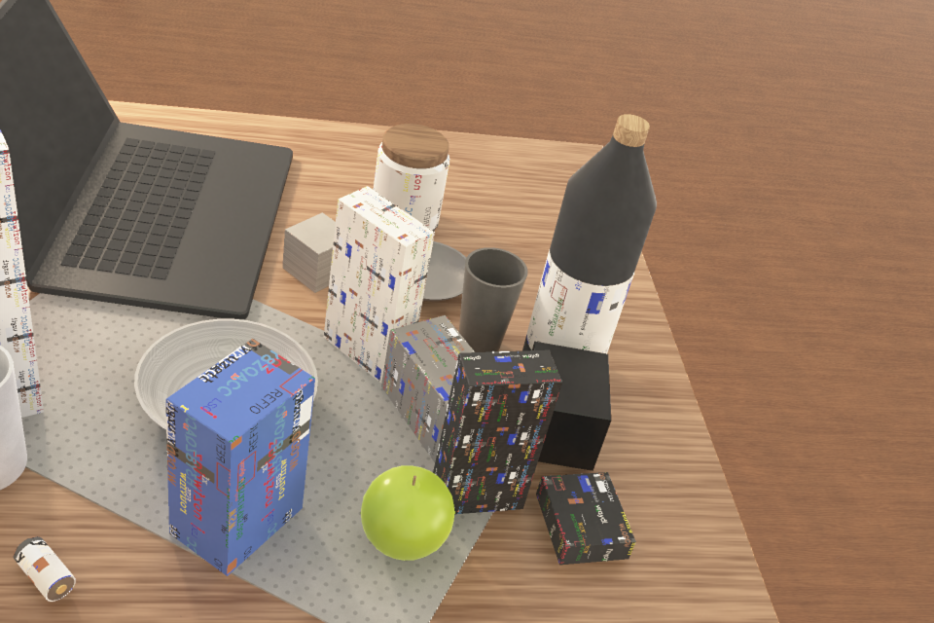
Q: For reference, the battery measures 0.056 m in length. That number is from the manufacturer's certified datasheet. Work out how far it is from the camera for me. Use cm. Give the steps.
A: Physical span = 5.6 cm (from the question)
Endpoints: (23, 541), (65, 594)
Span in pixels = sqrt((65 - 23)^2 + (594 - 541)^2) = 68 px
Focal length ≈ 1050 px
Distance = focal length * physical span / span in pixels = 1050 * 5.6 / 68 = 86.5 cm
